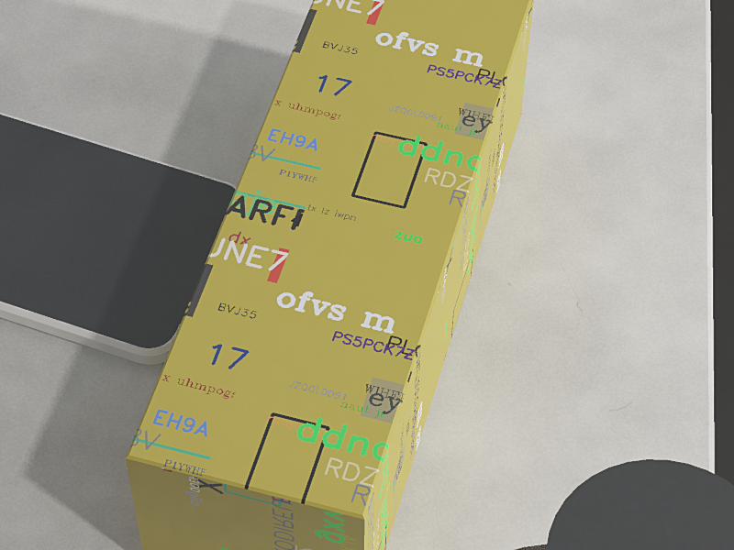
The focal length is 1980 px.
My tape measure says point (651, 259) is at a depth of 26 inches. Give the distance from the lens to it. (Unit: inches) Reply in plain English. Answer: Depth: 26 inches.
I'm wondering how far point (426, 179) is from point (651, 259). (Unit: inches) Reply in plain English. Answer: Straight line: 4 inches.
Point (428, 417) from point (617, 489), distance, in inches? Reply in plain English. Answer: It comes to 14.5 inches.
